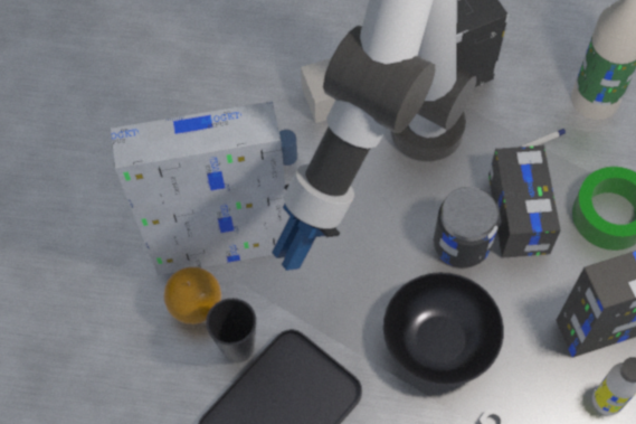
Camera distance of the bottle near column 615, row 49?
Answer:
1.45 m
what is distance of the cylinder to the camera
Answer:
1.52 m
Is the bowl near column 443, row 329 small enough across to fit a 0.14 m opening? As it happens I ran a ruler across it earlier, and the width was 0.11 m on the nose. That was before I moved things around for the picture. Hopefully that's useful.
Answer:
yes
